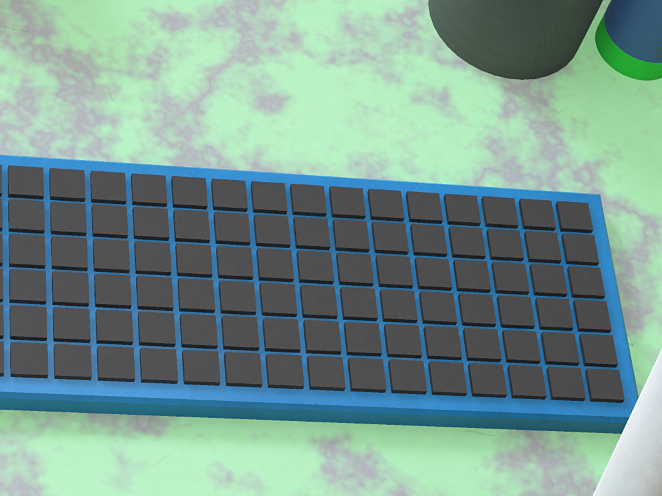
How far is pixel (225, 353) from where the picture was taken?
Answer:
100.8 cm.
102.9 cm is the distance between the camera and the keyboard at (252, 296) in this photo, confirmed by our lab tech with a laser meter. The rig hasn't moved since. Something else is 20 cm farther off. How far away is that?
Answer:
122.9 cm.
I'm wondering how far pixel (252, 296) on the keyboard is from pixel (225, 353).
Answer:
3.4 cm.
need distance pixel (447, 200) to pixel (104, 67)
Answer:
18 cm.
